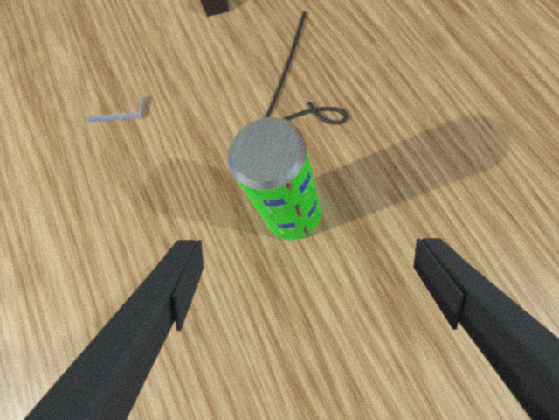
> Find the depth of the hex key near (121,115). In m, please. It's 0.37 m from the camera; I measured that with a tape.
0.37 m
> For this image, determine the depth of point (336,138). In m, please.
around 0.332 m
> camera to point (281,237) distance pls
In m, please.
around 0.305 m
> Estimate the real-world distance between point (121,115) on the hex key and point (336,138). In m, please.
around 0.196 m
